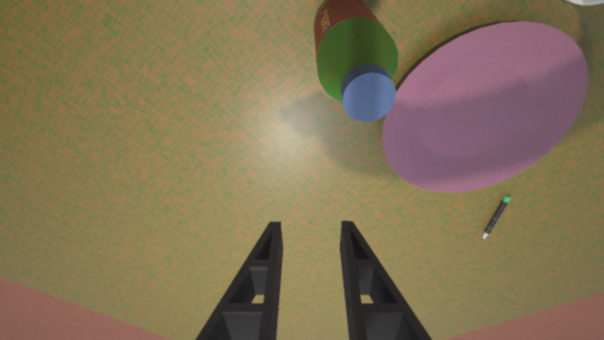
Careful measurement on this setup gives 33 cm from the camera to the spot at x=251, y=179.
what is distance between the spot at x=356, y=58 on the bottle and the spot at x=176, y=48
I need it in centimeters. ~17 cm
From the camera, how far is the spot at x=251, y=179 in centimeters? 33 cm
